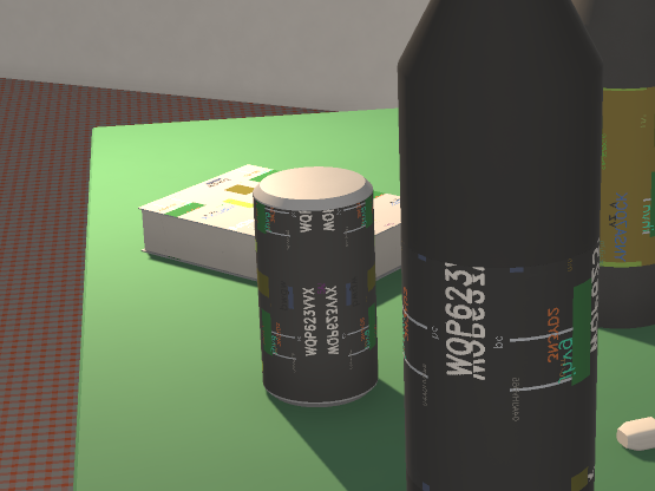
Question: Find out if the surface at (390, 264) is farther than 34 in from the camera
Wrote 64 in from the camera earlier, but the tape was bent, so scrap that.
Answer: yes

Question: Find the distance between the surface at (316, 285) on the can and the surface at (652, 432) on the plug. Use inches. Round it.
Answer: Between the surface at (316, 285) on the can and the surface at (652, 432) on the plug, the distance is 8 in.

